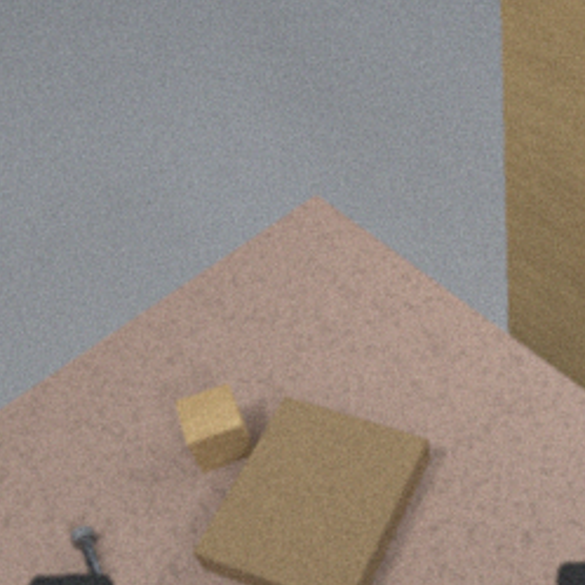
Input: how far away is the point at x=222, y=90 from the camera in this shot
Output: Roughly 234.2 cm.
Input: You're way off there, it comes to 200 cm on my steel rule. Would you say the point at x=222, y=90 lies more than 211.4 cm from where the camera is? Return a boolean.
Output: False
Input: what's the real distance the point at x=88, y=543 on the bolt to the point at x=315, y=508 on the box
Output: Roughly 12.3 cm.
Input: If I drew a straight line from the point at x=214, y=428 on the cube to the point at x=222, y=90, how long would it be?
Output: Roughly 157.2 cm.
